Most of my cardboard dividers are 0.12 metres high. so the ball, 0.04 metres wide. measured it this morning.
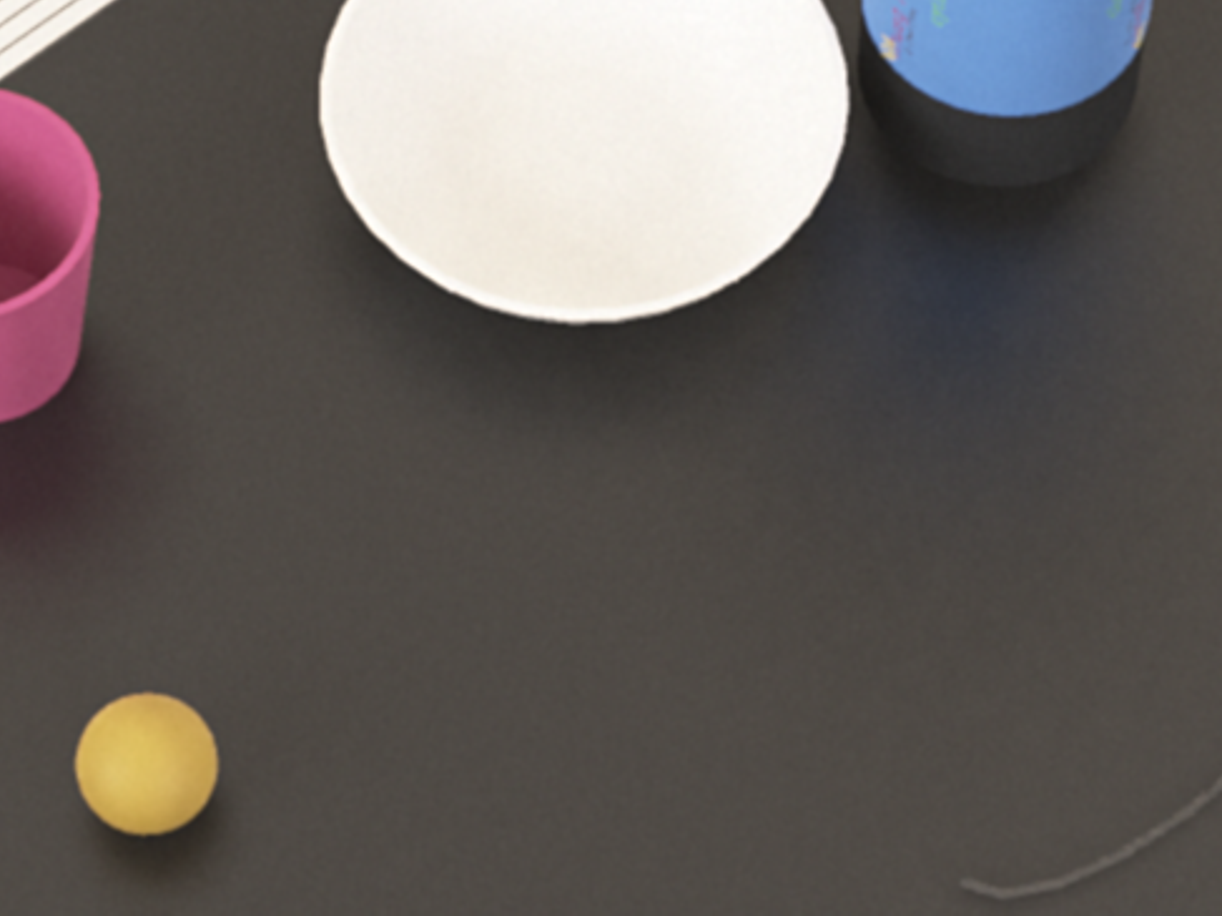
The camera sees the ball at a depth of 1.58 metres.
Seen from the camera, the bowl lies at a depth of 1.74 metres.
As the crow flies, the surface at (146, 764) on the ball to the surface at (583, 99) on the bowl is 0.29 metres.
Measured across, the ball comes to 0.04 metres.
